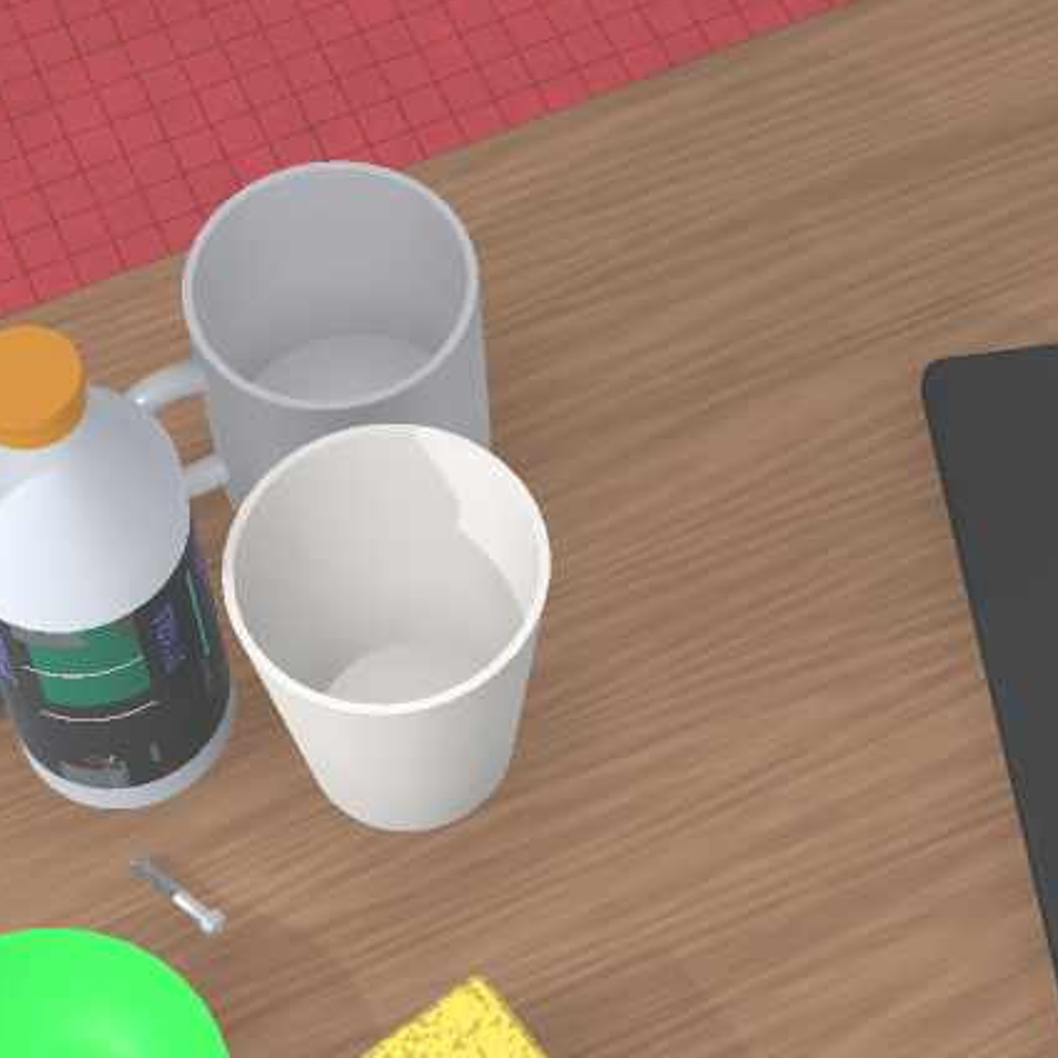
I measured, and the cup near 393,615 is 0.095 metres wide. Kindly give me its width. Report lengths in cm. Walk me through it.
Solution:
Actual size ~ 9.5 cm (your figure)
No estimate is needed, so the answer is 9.5 cm.
